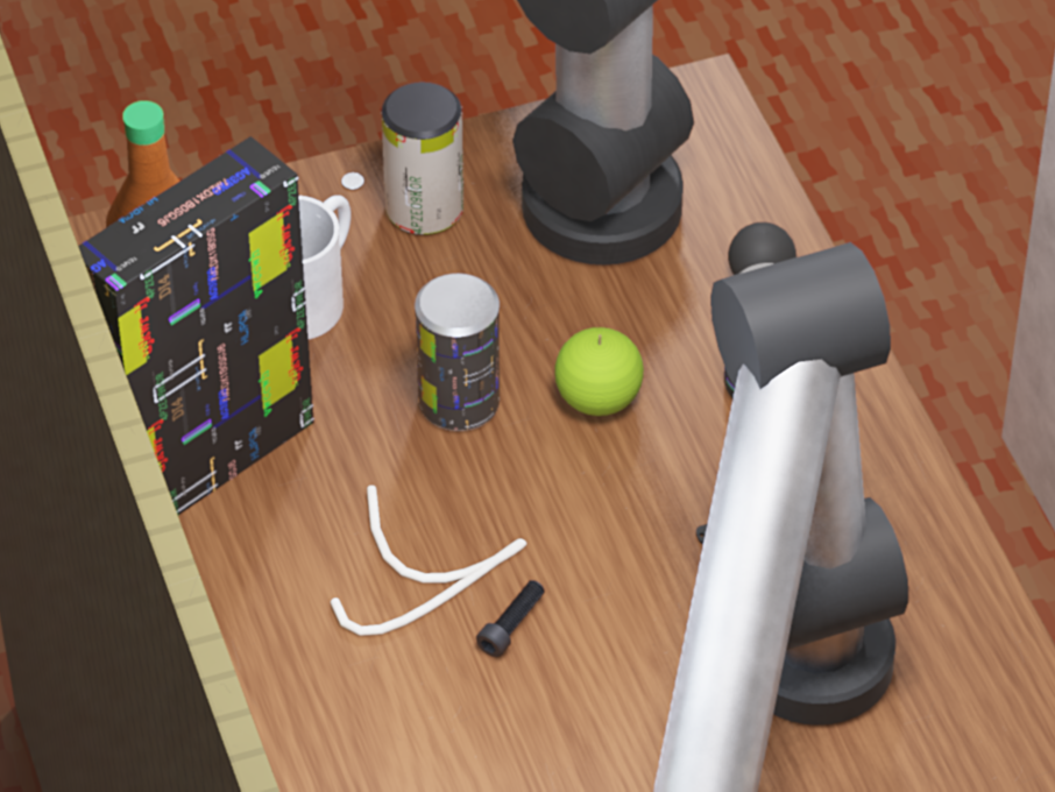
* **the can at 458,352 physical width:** 0.06 metres
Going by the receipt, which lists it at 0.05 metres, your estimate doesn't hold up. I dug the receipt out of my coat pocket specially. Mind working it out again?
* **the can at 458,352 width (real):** 0.05 metres
